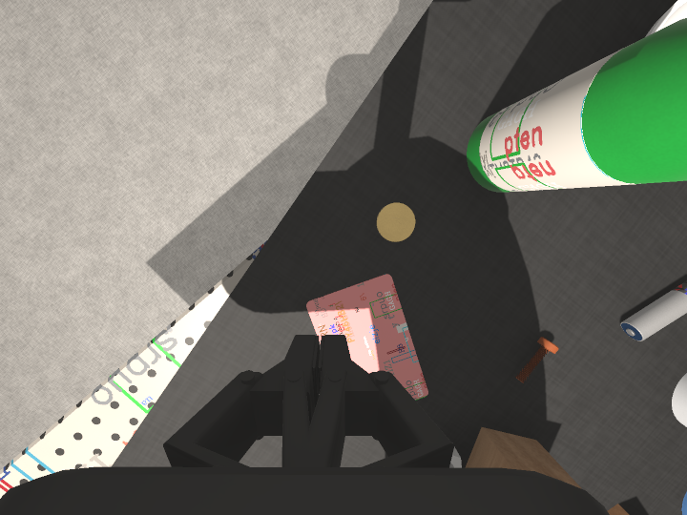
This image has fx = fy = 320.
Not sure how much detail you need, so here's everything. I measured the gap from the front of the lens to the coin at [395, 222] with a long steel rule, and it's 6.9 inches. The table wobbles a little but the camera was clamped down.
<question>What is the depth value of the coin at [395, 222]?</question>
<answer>6.9 inches</answer>
